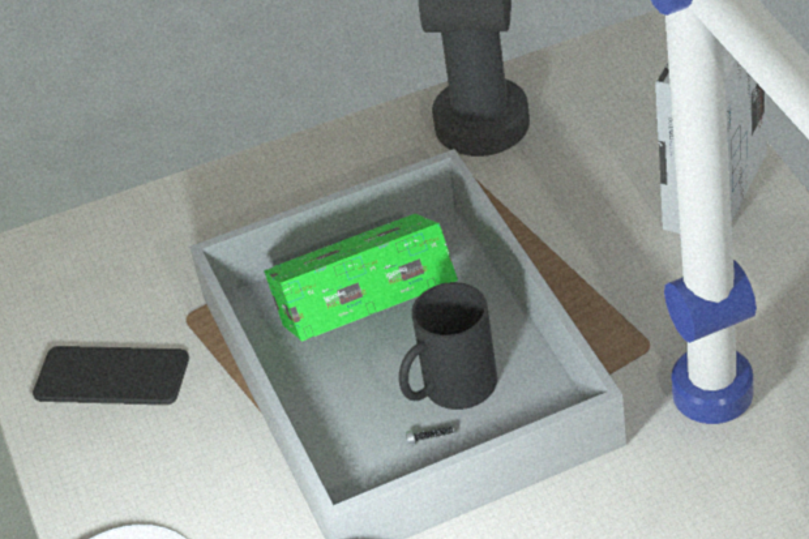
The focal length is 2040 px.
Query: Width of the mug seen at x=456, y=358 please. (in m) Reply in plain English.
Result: Something like 0.08 metres.
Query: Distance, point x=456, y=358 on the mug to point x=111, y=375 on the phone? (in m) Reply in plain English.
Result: approx 0.38 metres
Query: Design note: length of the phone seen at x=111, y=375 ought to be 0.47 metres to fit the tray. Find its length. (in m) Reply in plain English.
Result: It comes to about 0.15 metres.
